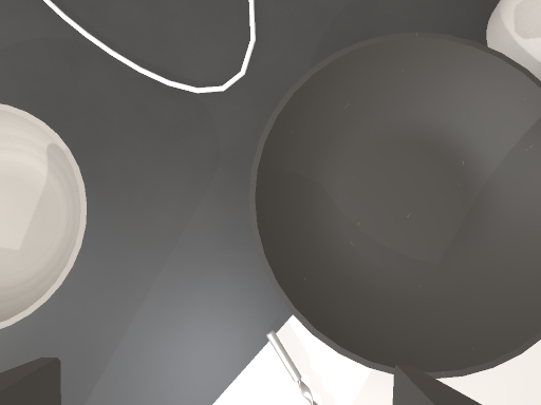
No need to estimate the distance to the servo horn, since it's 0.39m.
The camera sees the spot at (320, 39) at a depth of 0.234m.
